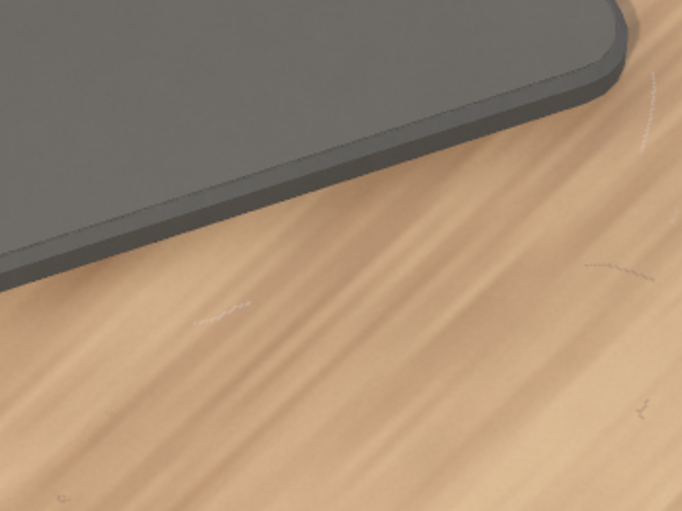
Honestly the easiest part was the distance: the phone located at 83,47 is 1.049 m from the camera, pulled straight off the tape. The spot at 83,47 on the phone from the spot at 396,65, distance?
Approx. 0.057 m
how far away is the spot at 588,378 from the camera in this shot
Approx. 1.025 m
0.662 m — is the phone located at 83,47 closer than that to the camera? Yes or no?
No
